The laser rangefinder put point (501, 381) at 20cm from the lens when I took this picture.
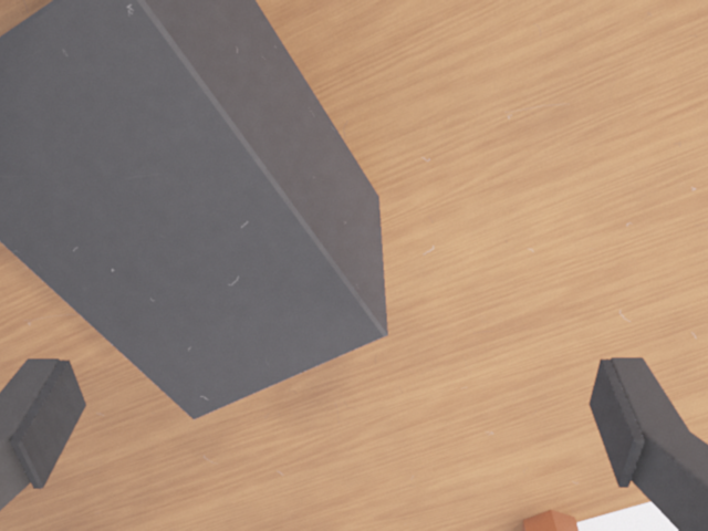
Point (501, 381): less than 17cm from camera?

No.

